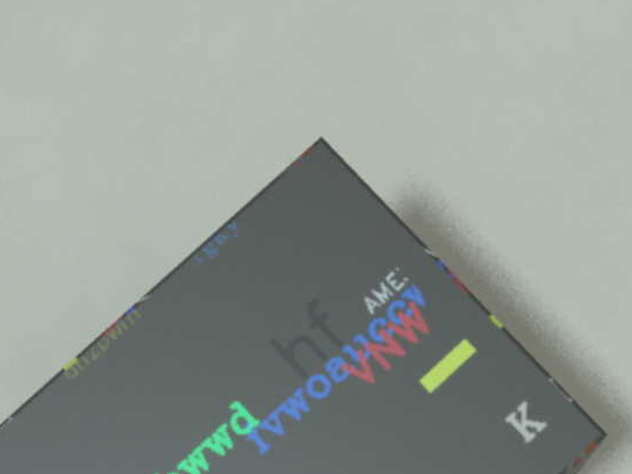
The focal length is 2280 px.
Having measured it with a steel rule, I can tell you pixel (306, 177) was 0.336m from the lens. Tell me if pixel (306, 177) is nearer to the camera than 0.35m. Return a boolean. True
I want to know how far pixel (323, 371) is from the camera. 0.329m
